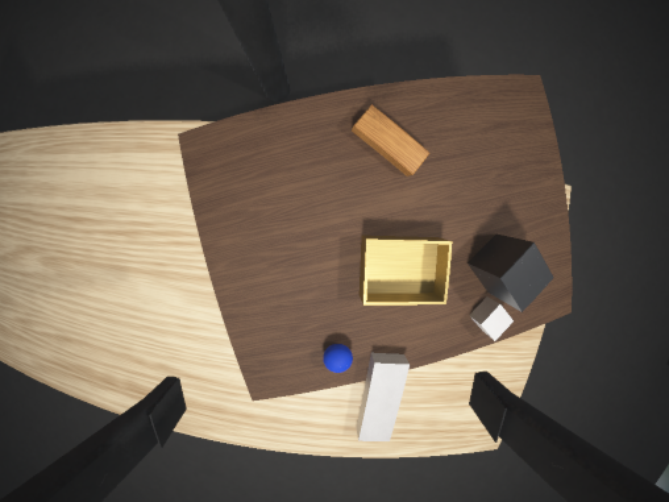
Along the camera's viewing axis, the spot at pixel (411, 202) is 41cm out.
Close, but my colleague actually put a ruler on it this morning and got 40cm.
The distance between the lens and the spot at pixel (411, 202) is 40cm.
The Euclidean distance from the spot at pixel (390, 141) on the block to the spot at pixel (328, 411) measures 39cm.
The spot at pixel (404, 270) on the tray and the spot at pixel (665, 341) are 249cm apart.
